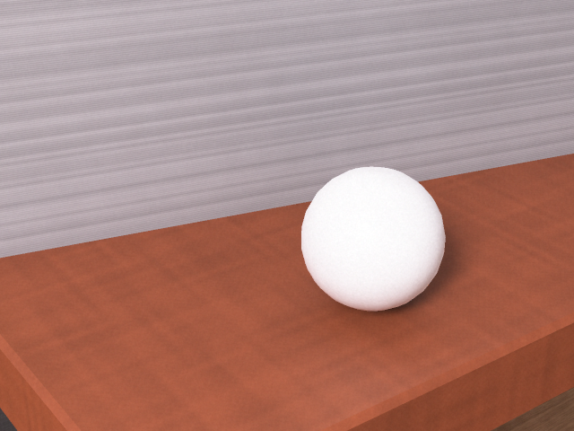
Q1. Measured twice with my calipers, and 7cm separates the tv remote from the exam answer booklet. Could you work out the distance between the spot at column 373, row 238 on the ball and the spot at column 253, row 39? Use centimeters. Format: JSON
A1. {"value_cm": 9.2}

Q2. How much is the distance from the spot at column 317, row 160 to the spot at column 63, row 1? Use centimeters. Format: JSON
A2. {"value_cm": 10.8}

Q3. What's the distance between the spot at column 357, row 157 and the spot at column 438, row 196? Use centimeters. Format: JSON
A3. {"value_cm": 3.4}

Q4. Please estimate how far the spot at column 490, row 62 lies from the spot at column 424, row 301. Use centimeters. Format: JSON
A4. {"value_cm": 11.1}

